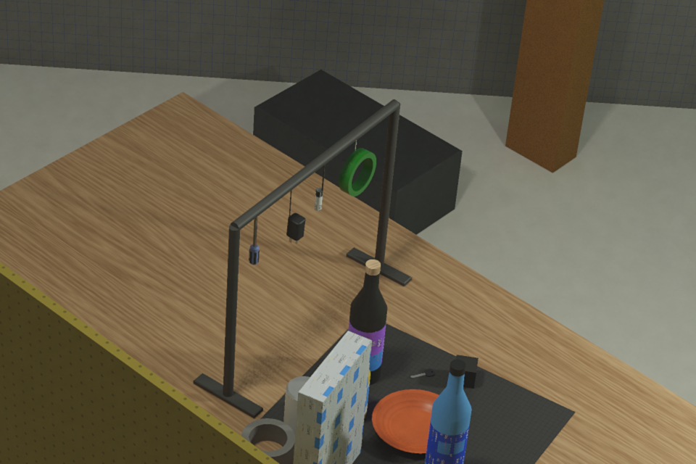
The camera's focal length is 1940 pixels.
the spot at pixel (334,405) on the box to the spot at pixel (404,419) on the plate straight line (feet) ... 1.2
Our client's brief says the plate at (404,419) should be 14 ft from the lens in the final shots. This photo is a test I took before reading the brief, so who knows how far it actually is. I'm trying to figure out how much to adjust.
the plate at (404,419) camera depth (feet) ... 13.1
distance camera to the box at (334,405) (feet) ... 11.9
